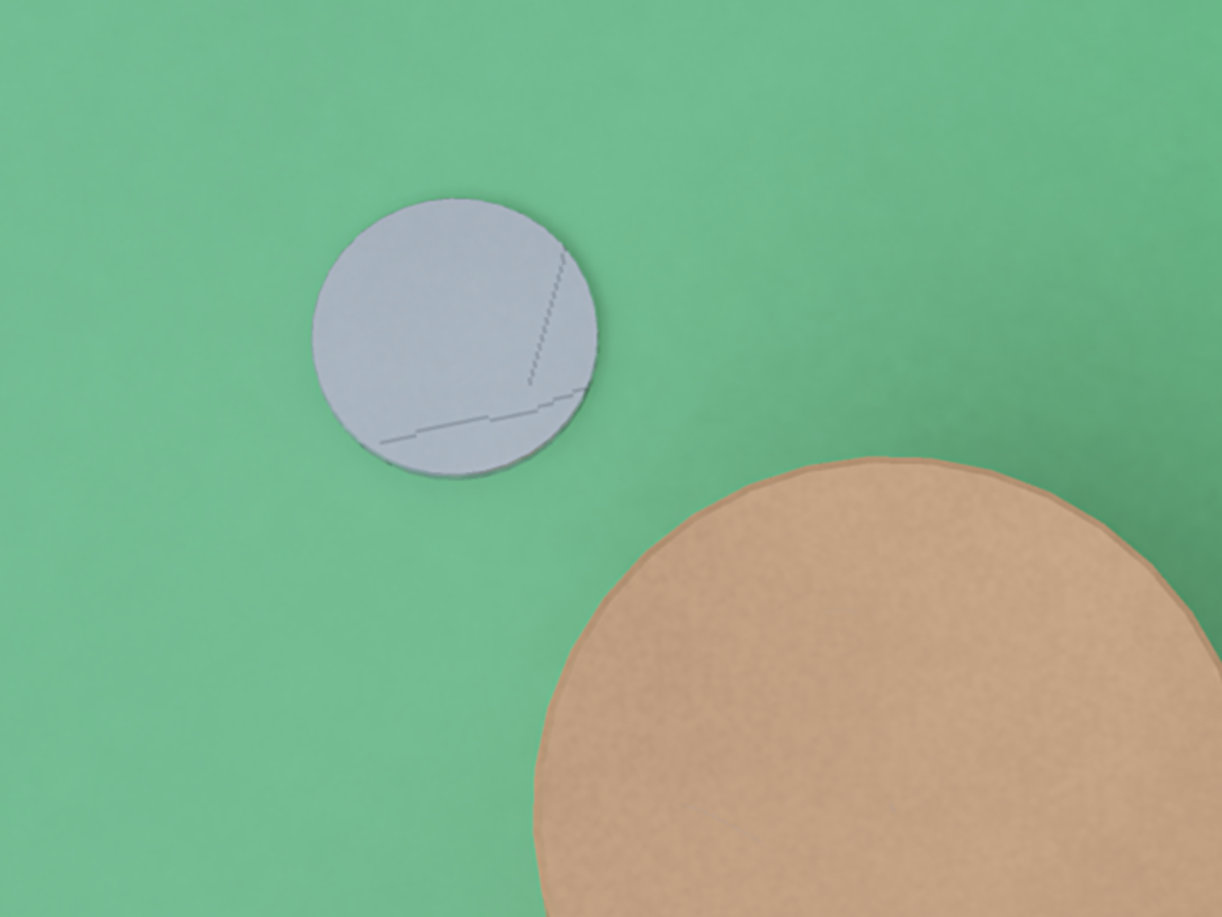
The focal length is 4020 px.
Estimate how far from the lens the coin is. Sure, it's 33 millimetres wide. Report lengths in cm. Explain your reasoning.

Real size ≈ 3.3 cm (your figure)
Opposite edges: (311, 339), (598, 339)
Apparent size = 598 − 311 = 287 px
Depth = focal length × real size / apparent size = 4020 × 3.3 / 287 = 46.2 cm
